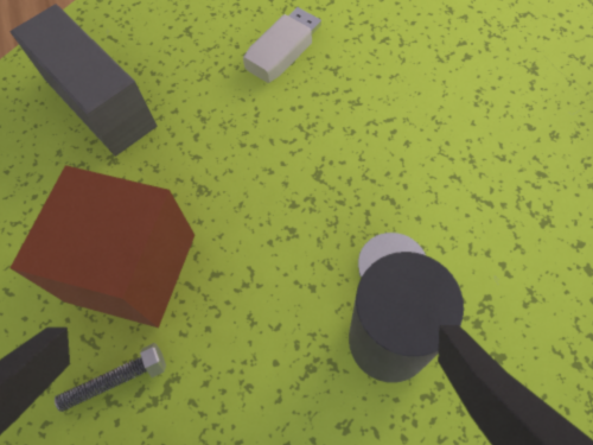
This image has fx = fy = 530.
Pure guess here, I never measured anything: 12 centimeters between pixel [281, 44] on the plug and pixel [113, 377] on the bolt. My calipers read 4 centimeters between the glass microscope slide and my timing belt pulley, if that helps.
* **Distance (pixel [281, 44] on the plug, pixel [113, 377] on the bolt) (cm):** 15
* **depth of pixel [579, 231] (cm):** 20
